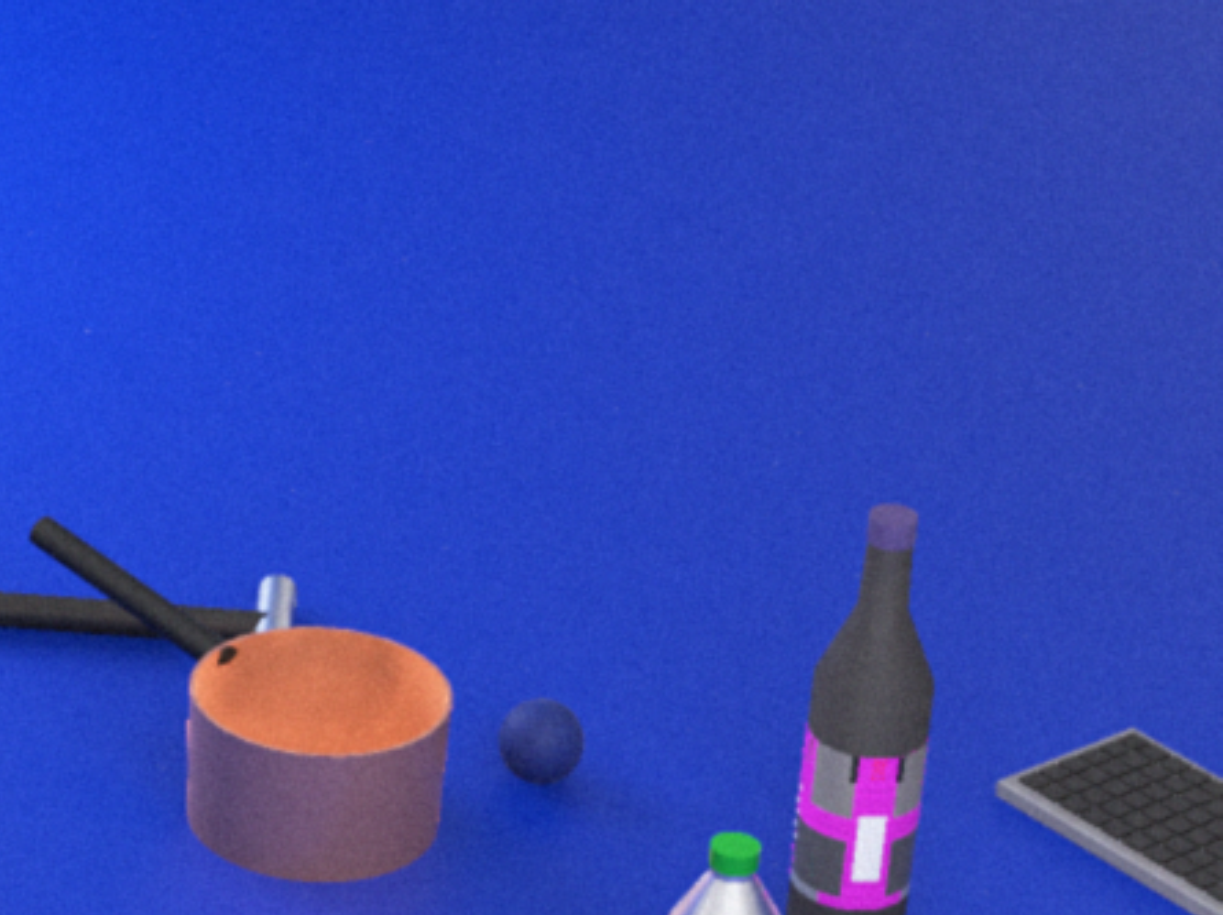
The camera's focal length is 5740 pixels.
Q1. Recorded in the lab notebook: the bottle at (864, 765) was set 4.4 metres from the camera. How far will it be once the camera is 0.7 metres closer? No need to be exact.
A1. That comes to 3.7 metres.

